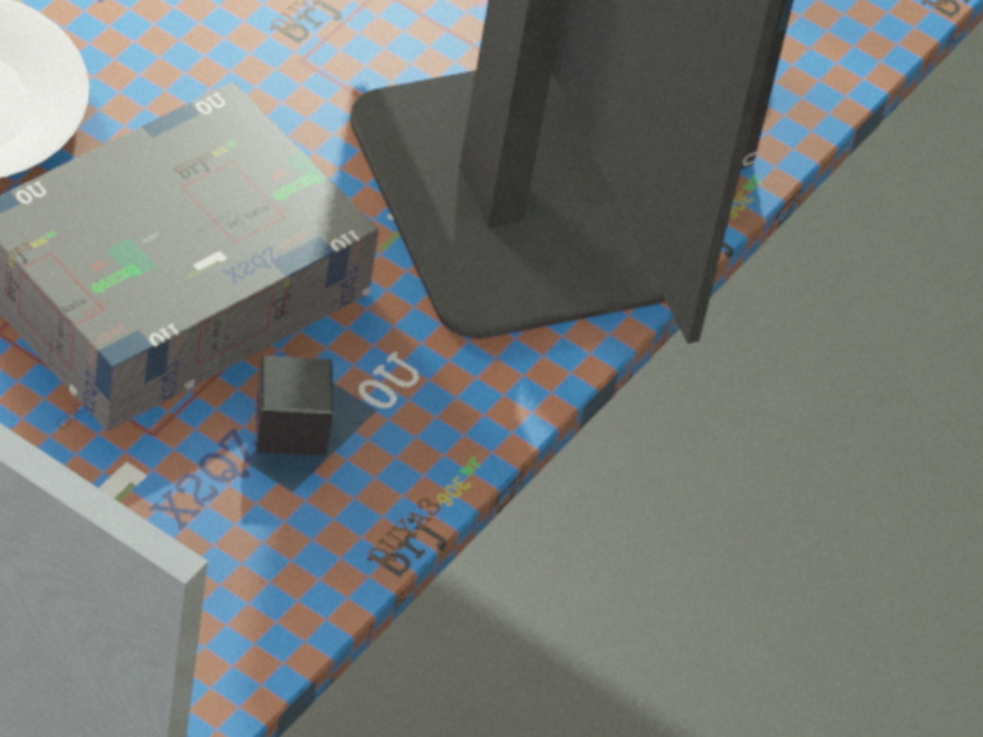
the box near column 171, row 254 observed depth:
2.86 meters.
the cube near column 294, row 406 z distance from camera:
2.81 meters.
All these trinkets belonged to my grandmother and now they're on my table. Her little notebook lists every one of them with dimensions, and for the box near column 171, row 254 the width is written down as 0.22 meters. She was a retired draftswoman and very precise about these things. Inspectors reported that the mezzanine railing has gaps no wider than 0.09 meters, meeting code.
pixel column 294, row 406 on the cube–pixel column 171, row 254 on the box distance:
0.13 meters.
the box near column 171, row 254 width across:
0.22 meters.
